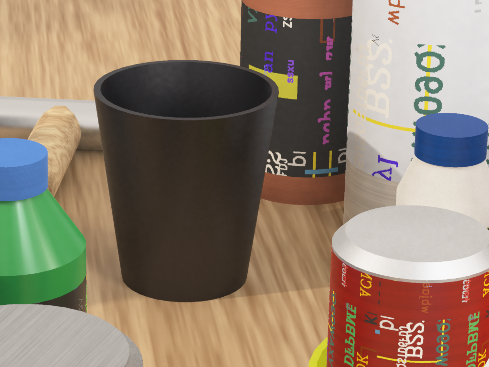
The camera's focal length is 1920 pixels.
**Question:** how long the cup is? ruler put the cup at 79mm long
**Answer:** 79mm, going by the figure you gave.

